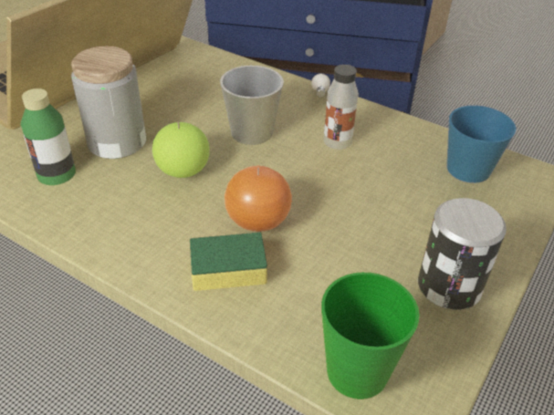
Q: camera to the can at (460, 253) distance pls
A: 63.4 cm.
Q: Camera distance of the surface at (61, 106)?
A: 98.5 cm.
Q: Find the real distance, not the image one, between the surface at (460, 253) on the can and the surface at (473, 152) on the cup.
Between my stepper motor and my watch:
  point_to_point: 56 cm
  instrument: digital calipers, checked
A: 23.4 cm.
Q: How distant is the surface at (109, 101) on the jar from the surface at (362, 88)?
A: 116.5 cm.
